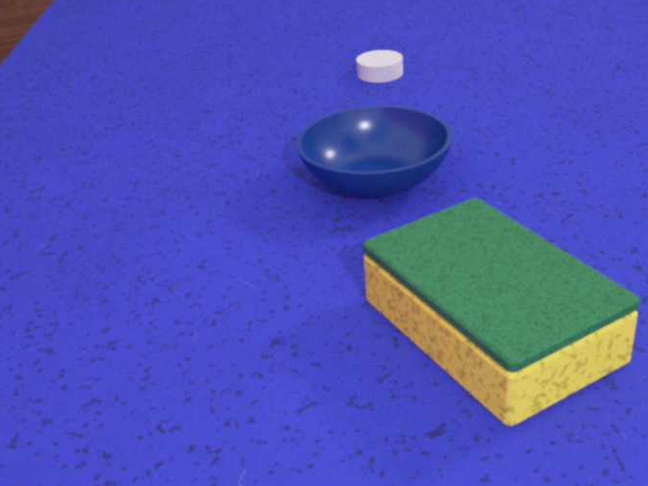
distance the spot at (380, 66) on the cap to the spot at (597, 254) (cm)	26.2
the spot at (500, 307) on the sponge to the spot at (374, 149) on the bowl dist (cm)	20.7
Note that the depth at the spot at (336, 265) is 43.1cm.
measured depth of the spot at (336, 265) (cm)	43.1
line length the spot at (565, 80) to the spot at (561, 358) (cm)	35.3
